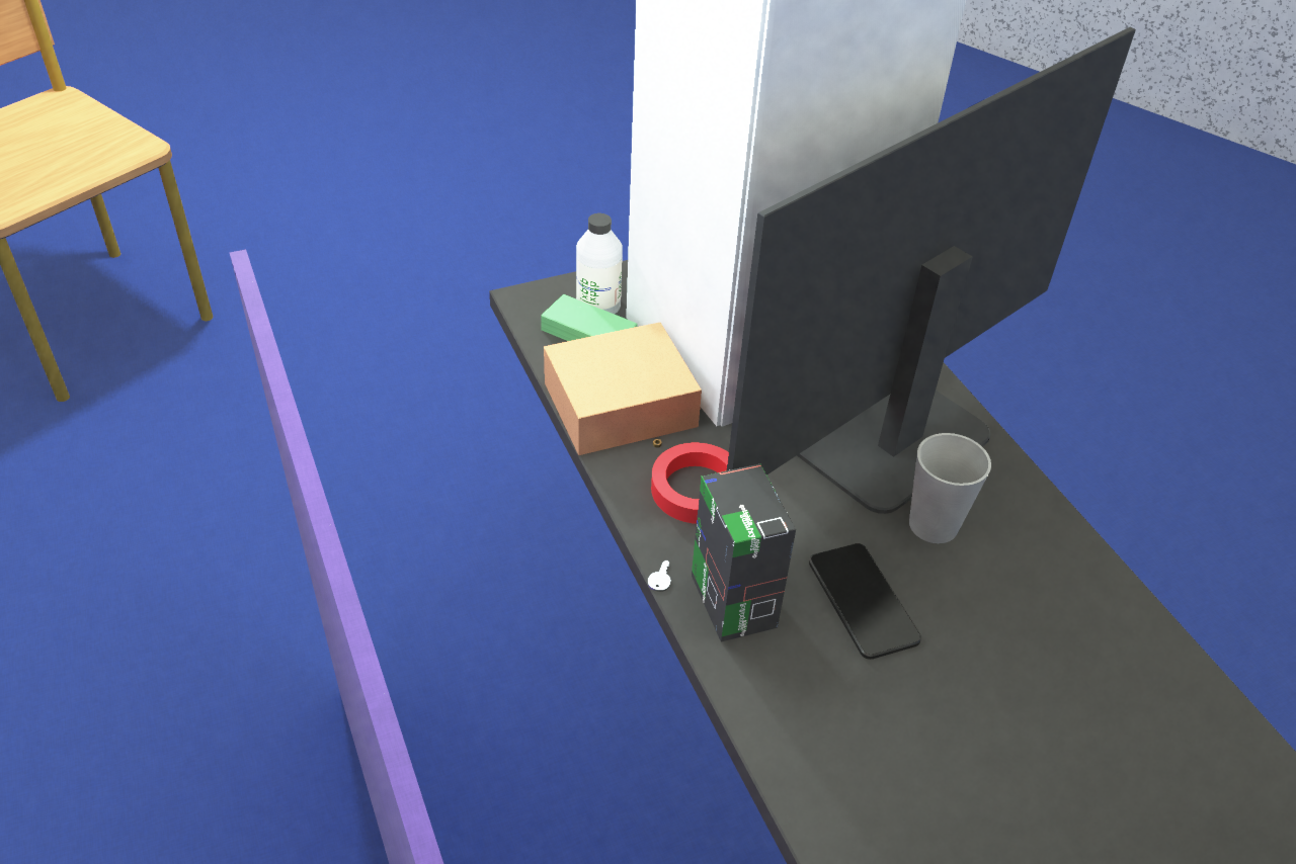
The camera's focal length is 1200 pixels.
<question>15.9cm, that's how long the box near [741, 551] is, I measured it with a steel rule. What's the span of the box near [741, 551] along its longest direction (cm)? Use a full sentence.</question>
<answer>The true length of the box near [741, 551], not its pixel size, is 15.9cm.</answer>
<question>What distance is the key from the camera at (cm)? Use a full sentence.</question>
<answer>Relative to the camera, the key sits at a depth of 112.5cm.</answer>
